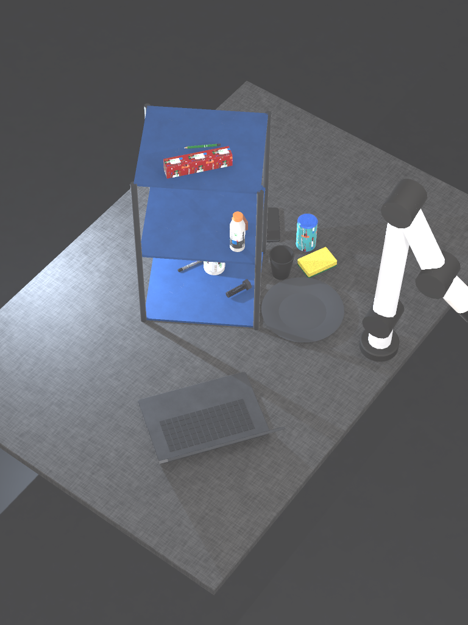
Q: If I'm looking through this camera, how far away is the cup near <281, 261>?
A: 447 centimeters.
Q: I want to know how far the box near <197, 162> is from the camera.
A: 386 centimeters.
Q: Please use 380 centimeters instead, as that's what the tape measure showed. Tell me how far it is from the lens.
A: 380 centimeters.
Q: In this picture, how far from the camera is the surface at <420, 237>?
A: 372 centimeters.
